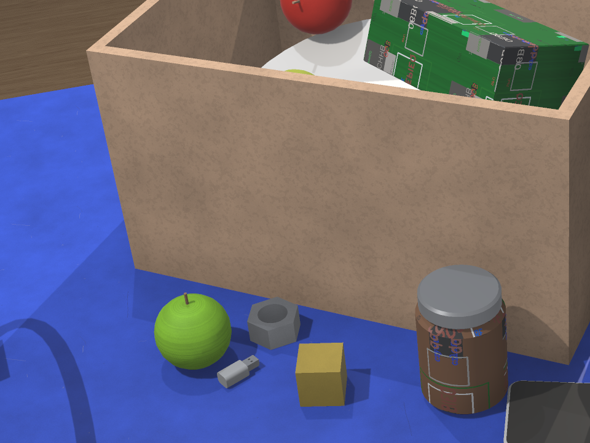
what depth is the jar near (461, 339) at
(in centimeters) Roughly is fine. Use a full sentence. The jar near (461, 339) sits 97 cm from the camera.
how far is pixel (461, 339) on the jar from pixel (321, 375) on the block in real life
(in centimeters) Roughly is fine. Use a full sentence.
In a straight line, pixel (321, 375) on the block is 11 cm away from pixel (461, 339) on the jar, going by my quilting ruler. Between pixel (321, 375) on the block and pixel (461, 339) on the jar, the distance is 11 cm.
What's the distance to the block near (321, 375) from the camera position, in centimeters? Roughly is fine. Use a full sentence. The block near (321, 375) sits 95 cm from the camera.
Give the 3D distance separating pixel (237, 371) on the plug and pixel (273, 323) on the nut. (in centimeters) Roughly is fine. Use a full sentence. The segment joining pixel (237, 371) on the plug and pixel (273, 323) on the nut has a length of 5 cm.
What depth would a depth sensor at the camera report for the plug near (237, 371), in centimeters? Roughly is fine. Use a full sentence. The z-distance from the camera to the plug near (237, 371) is 100 cm.
